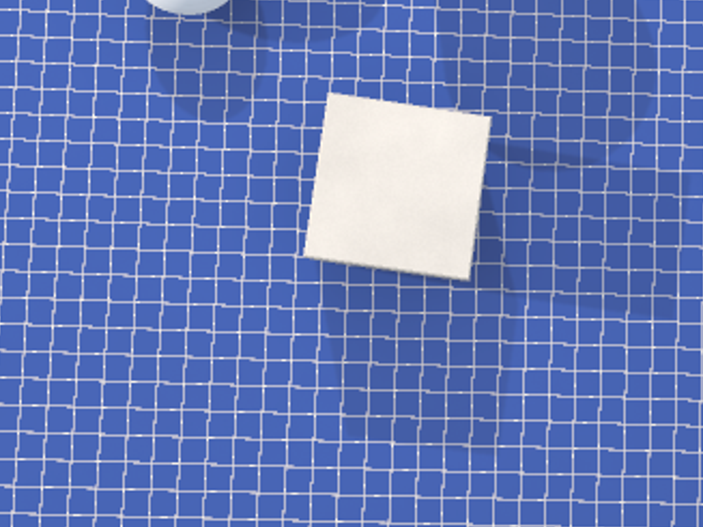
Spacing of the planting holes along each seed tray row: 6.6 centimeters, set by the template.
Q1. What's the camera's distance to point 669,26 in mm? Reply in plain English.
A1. Close to 355 millimeters.

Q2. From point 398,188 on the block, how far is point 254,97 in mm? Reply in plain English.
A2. roughly 83 millimeters

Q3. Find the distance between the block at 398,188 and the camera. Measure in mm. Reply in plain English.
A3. Depth: 305 millimeters.

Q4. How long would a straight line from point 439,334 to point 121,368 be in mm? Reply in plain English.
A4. approx 115 millimeters

